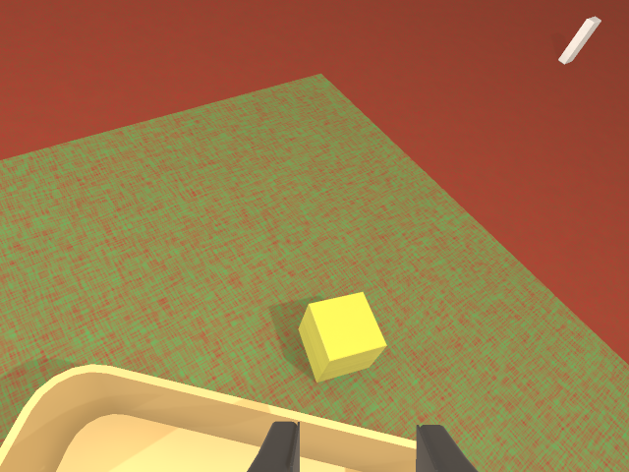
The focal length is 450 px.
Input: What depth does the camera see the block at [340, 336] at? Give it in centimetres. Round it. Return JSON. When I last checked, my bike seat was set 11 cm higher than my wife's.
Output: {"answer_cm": 32}
